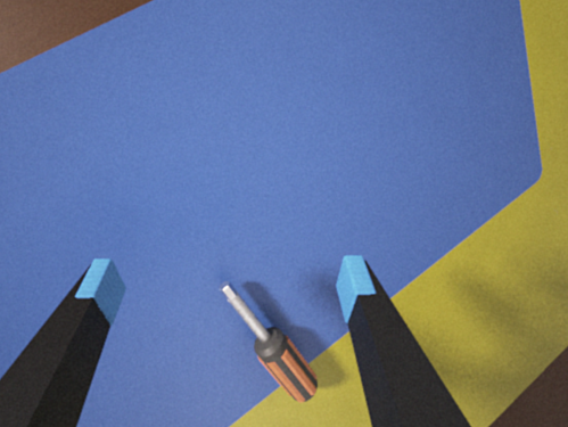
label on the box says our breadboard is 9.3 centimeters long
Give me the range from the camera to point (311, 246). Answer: roughly 22.6 centimeters
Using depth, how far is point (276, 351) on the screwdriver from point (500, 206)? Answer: roughly 25.2 centimeters
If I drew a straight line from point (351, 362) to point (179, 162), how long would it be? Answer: roughly 22.5 centimeters
